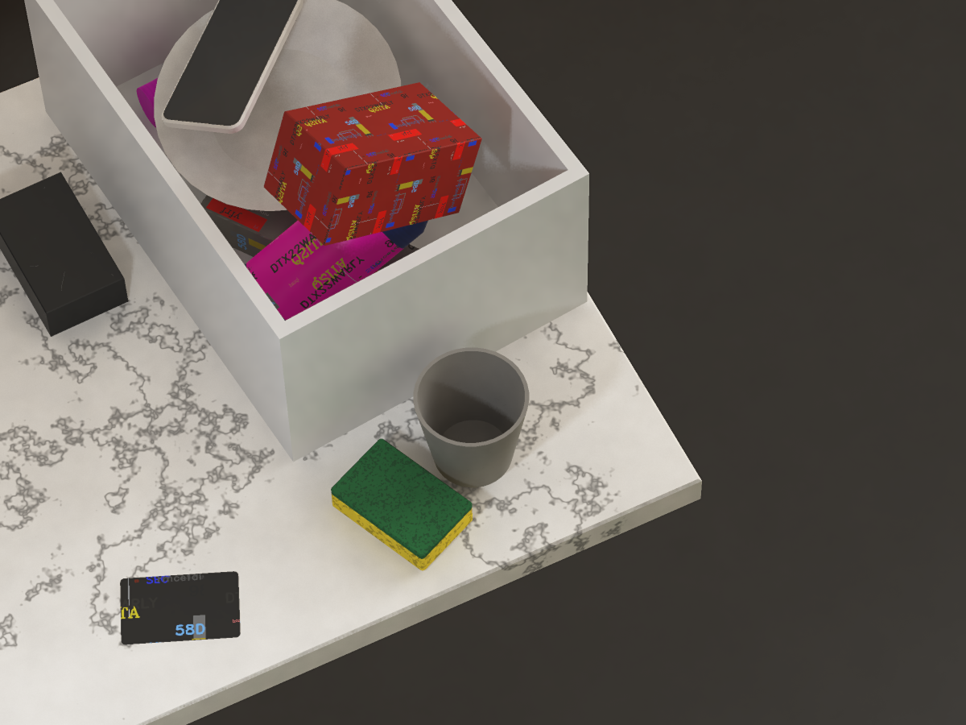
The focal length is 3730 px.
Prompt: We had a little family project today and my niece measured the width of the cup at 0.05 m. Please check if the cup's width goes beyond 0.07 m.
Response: no

